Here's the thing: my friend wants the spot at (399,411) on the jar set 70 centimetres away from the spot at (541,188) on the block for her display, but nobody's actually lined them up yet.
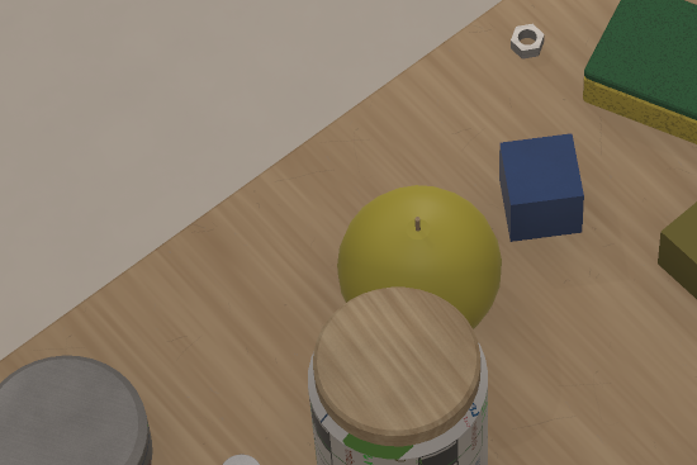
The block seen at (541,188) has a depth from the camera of 155 centimetres.
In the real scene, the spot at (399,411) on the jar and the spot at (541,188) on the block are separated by 19 centimetres, point to point.
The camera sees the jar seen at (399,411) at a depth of 141 centimetres.
